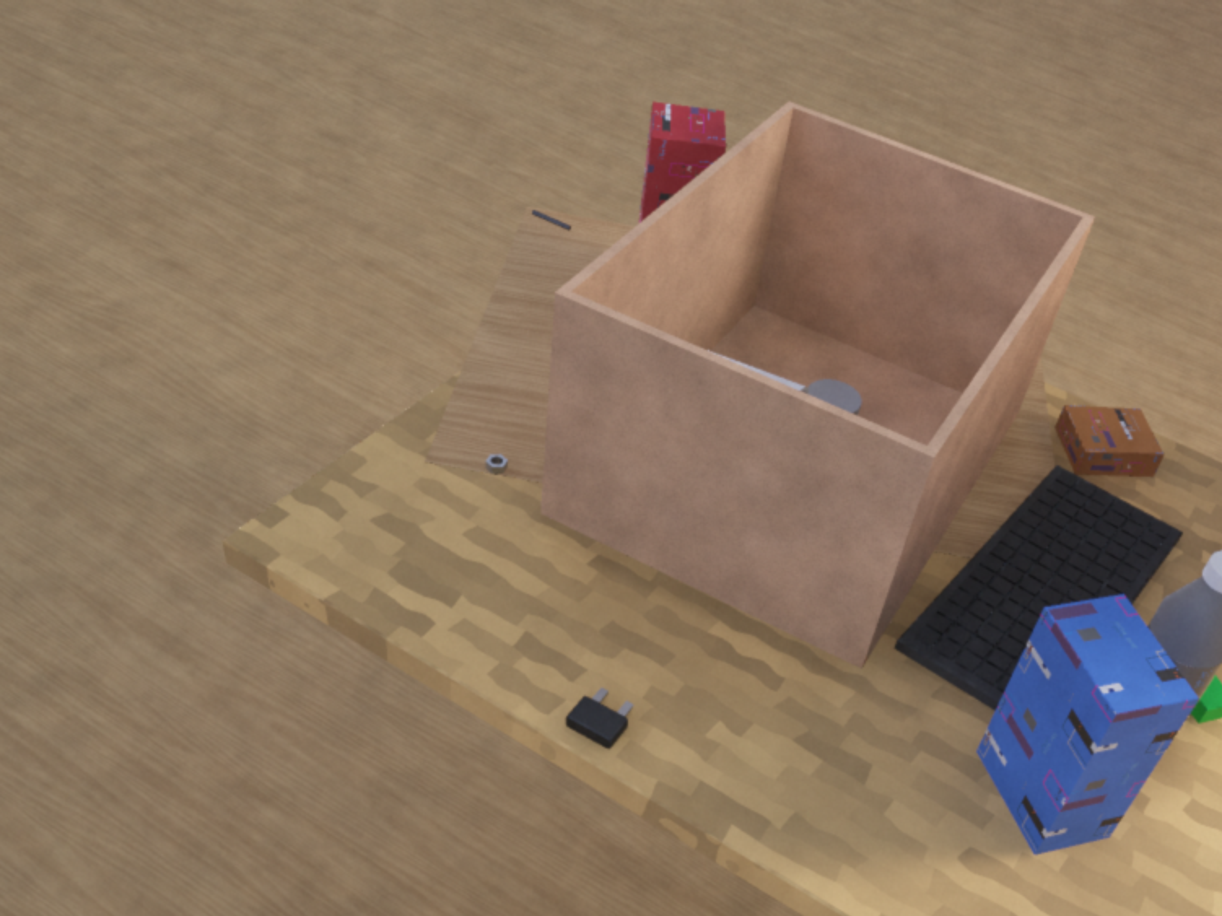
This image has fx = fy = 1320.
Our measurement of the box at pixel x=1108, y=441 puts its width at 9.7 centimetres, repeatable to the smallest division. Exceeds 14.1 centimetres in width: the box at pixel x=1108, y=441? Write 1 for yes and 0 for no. 0
